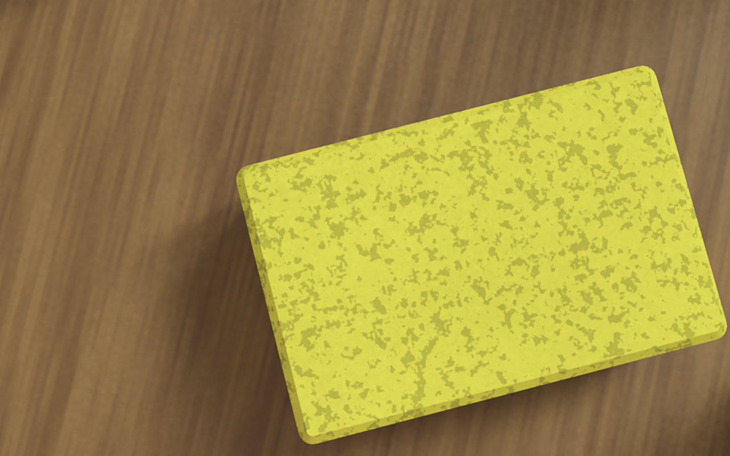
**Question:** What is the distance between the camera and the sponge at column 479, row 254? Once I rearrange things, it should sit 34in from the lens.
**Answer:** 7.9in.

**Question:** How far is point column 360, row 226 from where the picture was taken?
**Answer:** 7.9in.

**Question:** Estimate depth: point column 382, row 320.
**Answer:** 7.9in.

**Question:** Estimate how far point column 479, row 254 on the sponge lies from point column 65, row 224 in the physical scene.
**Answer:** 4.3in.

